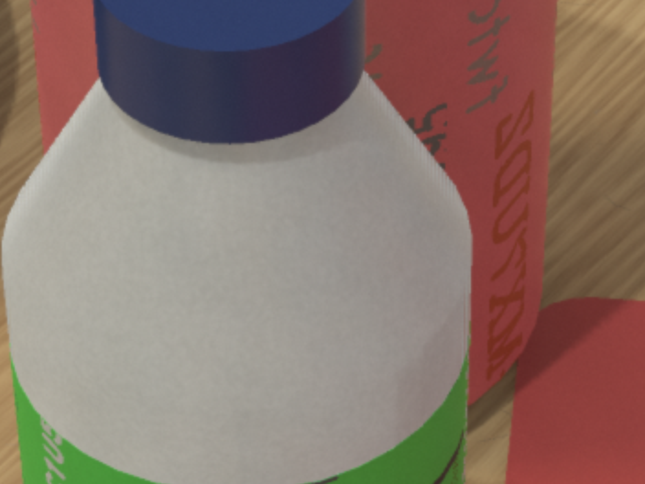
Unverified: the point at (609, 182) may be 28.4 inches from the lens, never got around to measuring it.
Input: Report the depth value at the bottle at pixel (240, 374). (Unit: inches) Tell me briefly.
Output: The depth of the bottle at pixel (240, 374) is 14.3 inches.
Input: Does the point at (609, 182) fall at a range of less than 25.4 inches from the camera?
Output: Yes.
